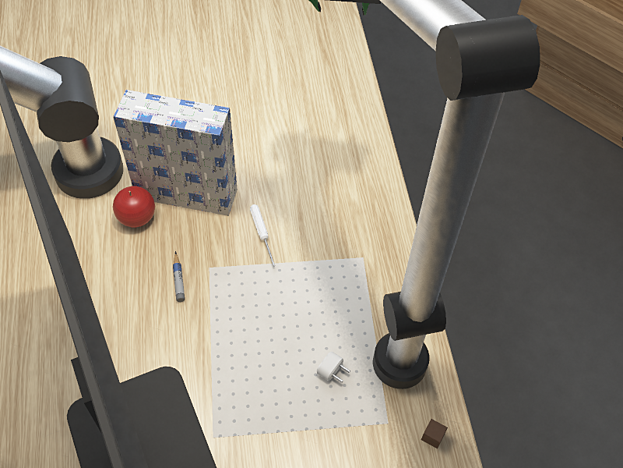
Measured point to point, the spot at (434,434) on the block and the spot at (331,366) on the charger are 0.17 meters apart.
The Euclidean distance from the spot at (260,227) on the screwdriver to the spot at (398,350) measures 0.33 meters.
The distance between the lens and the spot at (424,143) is 2.46 meters.
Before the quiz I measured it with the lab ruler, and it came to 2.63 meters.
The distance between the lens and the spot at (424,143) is 2.63 meters.
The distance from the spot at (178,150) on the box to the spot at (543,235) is 1.5 meters.
